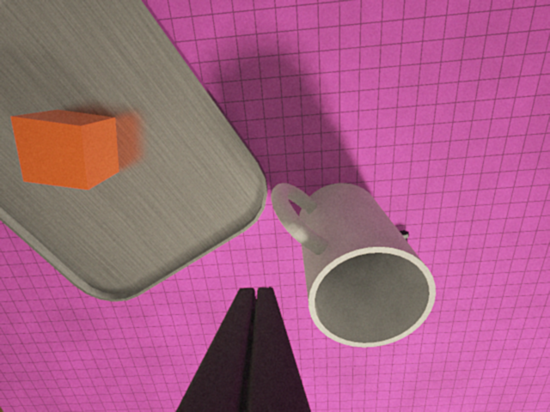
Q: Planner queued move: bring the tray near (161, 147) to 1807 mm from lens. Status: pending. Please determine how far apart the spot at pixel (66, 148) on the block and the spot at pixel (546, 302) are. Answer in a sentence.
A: The distance is about 408 mm.
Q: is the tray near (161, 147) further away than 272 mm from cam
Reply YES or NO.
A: NO.
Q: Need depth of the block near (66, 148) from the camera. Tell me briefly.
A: Looks like 184 mm.
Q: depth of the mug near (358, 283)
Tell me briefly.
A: Approximately 219 mm.
